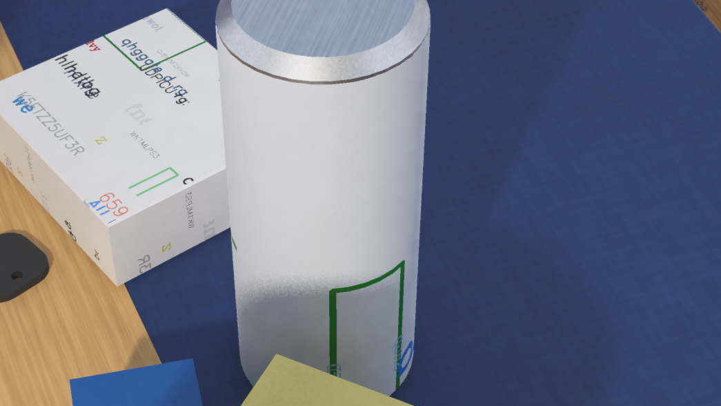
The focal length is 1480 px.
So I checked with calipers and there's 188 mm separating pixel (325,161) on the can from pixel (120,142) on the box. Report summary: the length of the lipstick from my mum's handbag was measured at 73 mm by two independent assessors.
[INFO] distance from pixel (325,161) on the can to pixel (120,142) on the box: 188 mm
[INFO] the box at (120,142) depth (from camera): 650 mm
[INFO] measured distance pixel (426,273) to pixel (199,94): 133 mm
